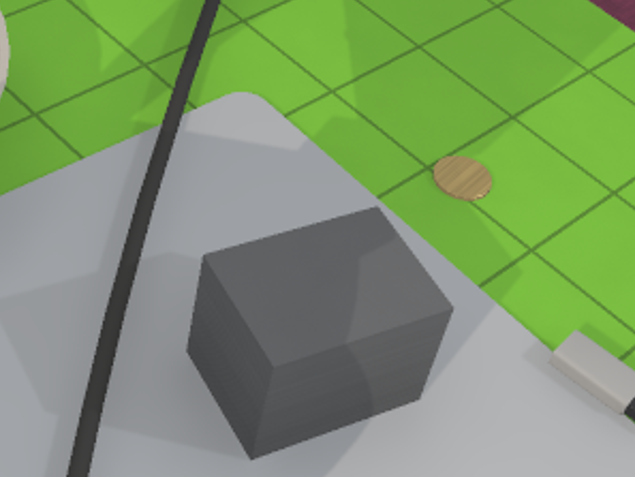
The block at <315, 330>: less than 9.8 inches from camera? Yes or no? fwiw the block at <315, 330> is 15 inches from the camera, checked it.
No.
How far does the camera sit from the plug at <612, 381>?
17.2 inches.
